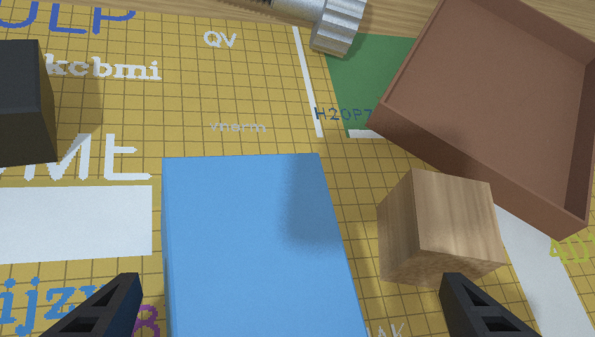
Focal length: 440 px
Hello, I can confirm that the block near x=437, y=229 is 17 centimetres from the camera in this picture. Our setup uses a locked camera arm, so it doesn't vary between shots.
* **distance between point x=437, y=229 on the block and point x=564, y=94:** 19 centimetres
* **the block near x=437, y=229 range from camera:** 17 centimetres
